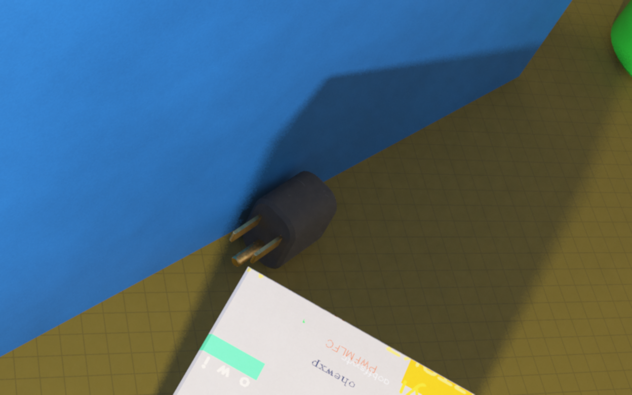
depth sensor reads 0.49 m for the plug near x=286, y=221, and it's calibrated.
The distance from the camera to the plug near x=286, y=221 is 0.49 m.
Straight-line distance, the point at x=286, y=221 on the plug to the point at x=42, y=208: 0.13 m.
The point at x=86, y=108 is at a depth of 0.35 m.
